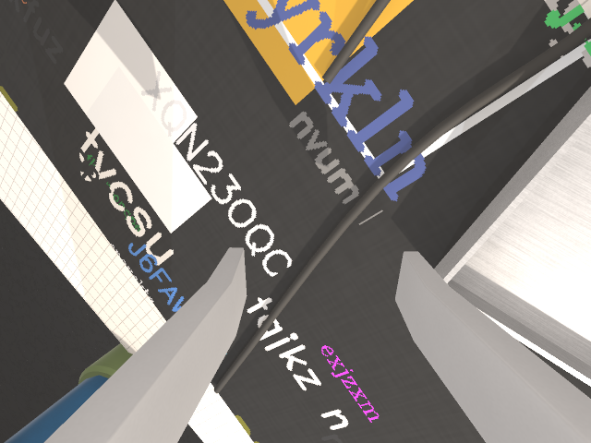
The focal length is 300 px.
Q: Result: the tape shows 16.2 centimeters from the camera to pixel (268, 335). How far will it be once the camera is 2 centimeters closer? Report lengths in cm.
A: 14.2 centimeters
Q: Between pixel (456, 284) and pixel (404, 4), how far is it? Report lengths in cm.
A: 10.3 centimeters
